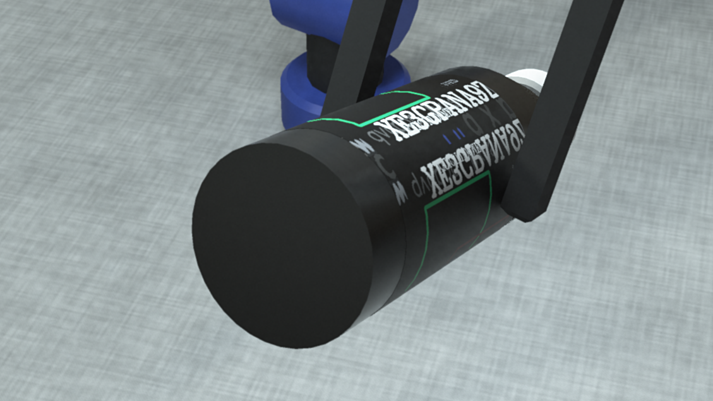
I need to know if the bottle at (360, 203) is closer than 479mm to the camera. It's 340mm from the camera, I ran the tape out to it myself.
yes
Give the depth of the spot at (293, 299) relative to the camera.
approx. 356mm
